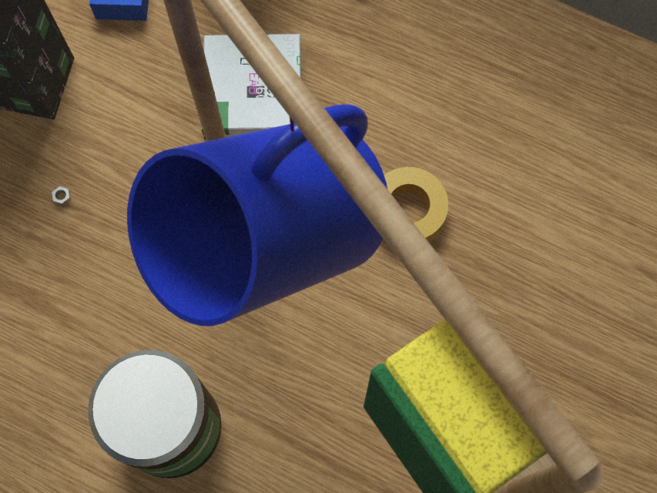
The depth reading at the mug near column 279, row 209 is 43.6 cm.
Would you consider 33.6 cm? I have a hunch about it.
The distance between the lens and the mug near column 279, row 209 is 43.6 cm.
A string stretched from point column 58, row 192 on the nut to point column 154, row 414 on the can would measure 24.1 cm.
